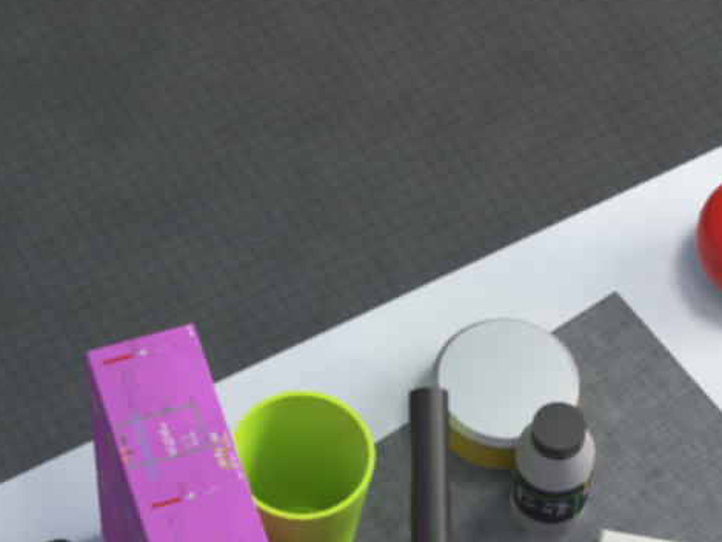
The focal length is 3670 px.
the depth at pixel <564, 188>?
Roughly 3.2 m.
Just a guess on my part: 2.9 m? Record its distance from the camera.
Roughly 3.2 m.
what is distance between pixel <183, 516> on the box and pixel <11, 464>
Roughly 1.21 m.
